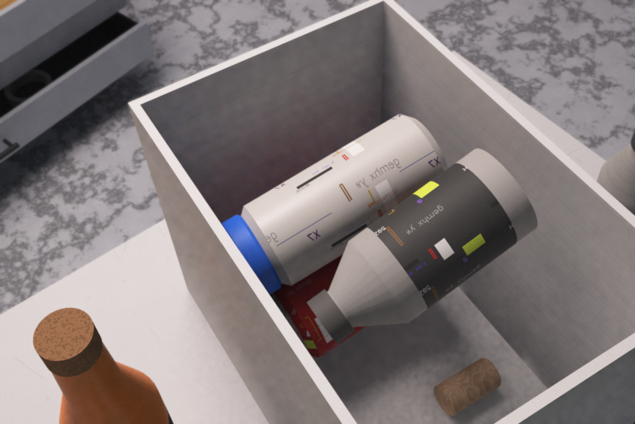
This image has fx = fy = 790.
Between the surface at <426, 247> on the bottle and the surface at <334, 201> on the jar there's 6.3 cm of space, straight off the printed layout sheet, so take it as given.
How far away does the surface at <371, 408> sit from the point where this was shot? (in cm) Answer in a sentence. Measured from the camera, the surface at <371, 408> is 43.4 cm away.
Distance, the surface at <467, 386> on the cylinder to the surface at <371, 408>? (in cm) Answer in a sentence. As the crow flies, the surface at <467, 386> on the cylinder to the surface at <371, 408> is 5.4 cm.
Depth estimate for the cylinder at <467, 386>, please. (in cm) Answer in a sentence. The distance between the lens and the cylinder at <467, 386> is 42.1 cm.
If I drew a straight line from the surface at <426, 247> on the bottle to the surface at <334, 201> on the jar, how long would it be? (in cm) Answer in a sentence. Between the surface at <426, 247> on the bottle and the surface at <334, 201> on the jar, the distance is 6.3 cm.
